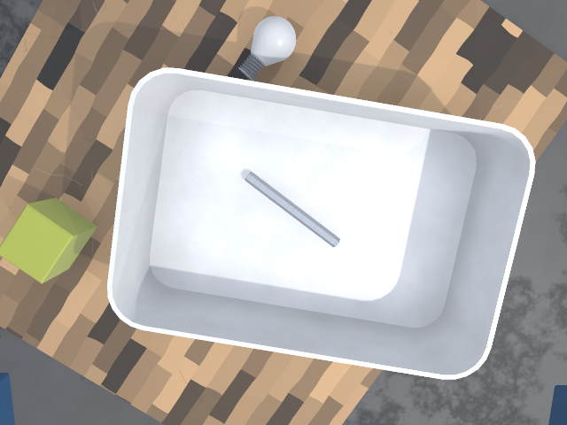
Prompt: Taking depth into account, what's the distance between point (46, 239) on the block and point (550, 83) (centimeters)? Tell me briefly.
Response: Around 37.6 centimetres, point to point.

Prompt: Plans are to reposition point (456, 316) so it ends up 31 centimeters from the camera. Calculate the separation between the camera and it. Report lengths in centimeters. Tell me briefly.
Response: 32.5 centimetres or so.

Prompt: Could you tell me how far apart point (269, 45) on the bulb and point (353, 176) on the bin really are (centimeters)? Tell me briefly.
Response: Around 11.1 centimetres.

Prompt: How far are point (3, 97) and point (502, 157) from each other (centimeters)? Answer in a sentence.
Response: I get 35.7 centimetres.

